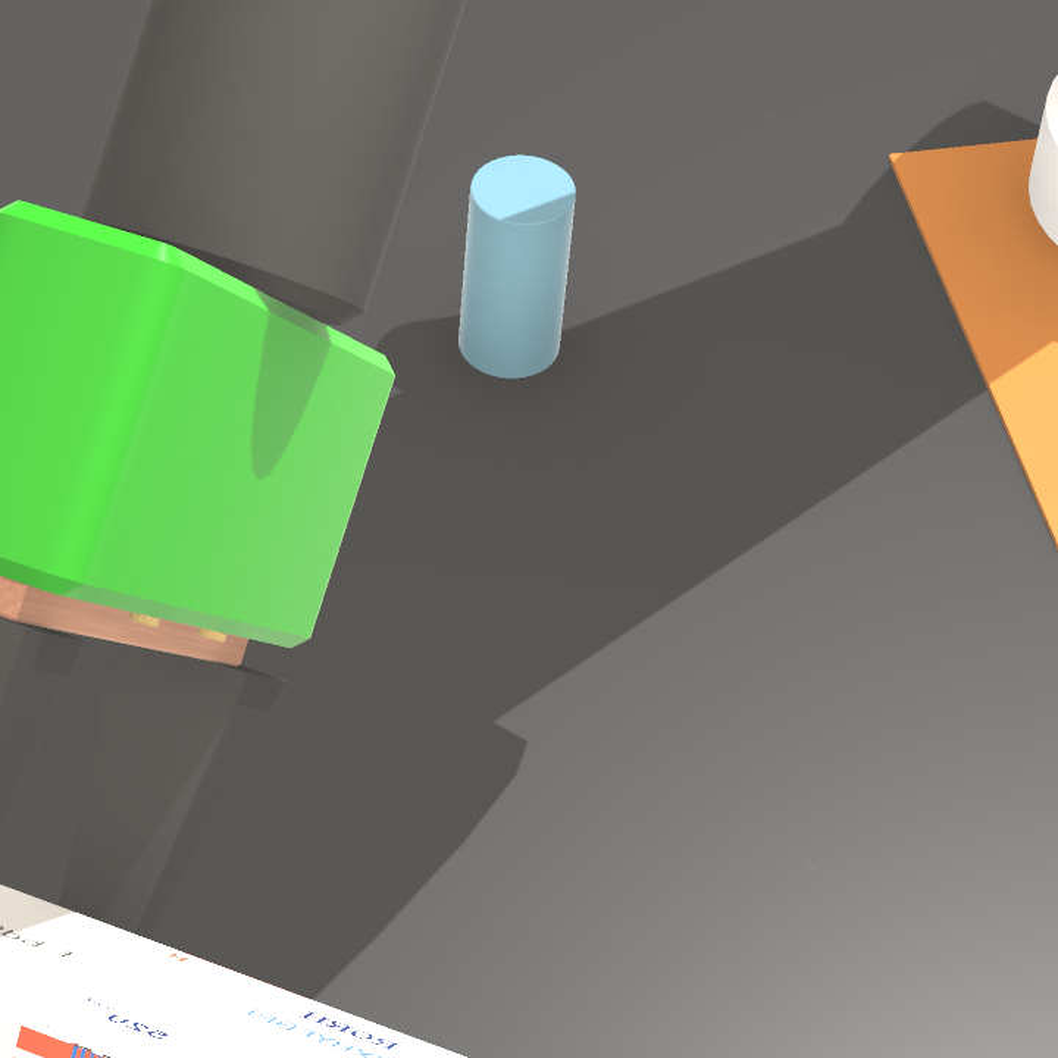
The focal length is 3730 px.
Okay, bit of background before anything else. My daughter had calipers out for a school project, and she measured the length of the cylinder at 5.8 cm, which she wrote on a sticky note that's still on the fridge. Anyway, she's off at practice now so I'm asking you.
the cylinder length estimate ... 5.8 cm
